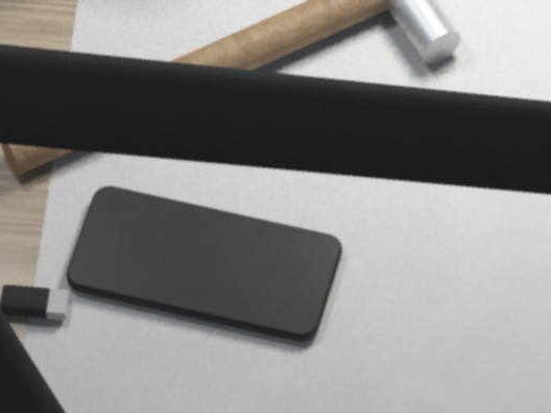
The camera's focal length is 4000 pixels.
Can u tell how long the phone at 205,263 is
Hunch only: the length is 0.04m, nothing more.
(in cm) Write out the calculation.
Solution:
Distance ≈ 232.9 cm
Edges: (80, 235), (330, 291)
Size in the image = √((330 − 80)² + (291 − 235)²) = 256 px
Actual size = distance × size in the image / focal length = 232.9 × 256 / 4000 = 14.9 cm
